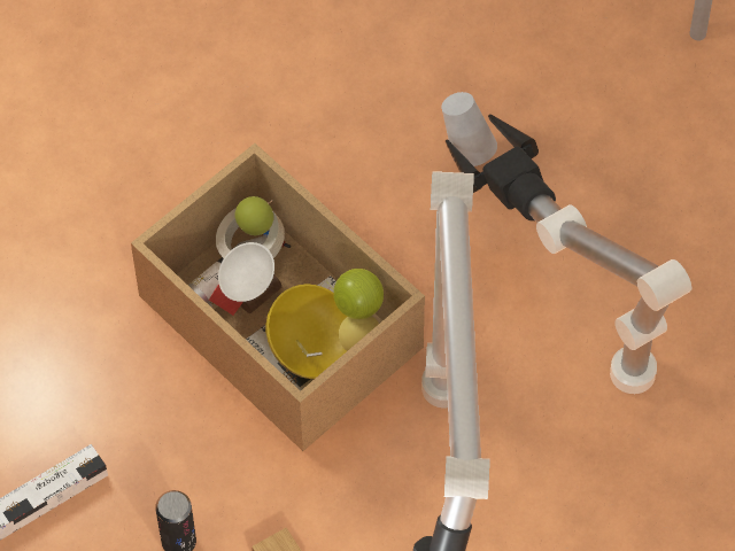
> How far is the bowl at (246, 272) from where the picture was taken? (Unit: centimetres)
approx. 434 centimeters
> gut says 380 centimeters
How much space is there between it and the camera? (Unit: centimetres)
approx. 434 centimeters
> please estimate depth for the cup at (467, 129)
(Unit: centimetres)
approx. 447 centimeters
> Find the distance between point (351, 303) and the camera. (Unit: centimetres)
approx. 426 centimeters
